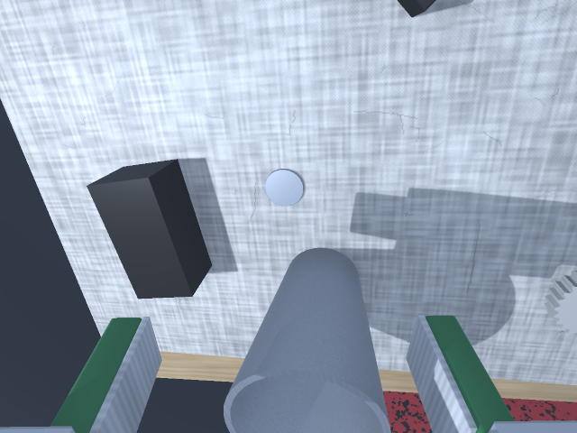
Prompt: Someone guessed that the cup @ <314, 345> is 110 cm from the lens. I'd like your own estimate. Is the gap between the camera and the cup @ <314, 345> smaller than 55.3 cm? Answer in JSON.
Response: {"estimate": true}

